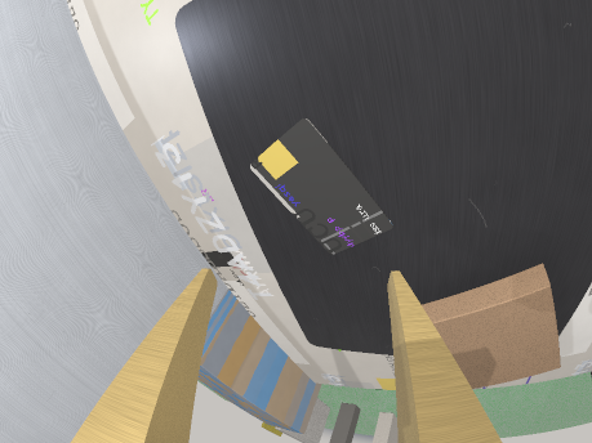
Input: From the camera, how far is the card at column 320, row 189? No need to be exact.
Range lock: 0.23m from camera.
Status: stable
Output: 0.23m.
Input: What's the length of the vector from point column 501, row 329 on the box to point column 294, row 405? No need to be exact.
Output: Straight line: 1.9m.
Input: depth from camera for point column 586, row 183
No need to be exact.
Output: 0.13m from the camera.
